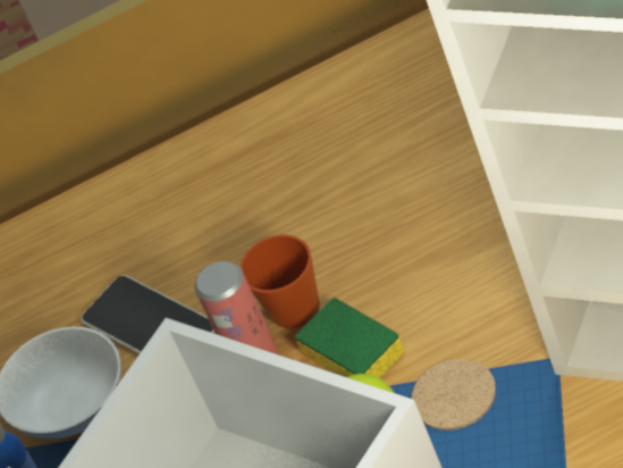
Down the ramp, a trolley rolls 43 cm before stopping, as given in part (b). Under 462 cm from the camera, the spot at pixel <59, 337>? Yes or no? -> yes
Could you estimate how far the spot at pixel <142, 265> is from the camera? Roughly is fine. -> 321 cm
